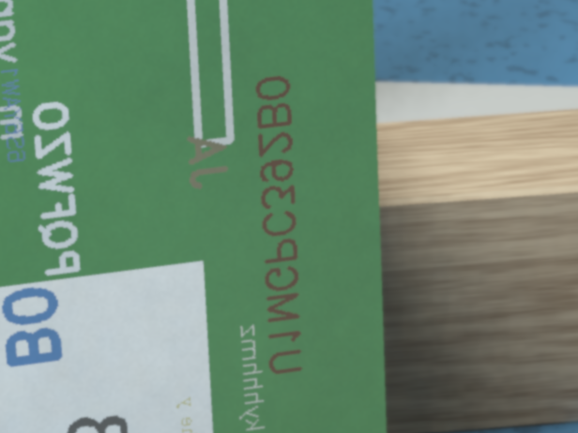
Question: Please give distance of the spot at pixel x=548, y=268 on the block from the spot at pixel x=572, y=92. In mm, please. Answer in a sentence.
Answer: Between the spot at pixel x=548, y=268 on the block and the spot at pixel x=572, y=92, the distance is 134 millimetres.

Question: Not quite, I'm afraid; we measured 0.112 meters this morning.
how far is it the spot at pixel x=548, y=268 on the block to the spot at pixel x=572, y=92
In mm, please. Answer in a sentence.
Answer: As the crow flies, the spot at pixel x=548, y=268 on the block to the spot at pixel x=572, y=92 is 112 millimetres.

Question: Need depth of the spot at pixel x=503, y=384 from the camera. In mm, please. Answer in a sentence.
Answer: The depth of the spot at pixel x=503, y=384 is 550 millimetres.

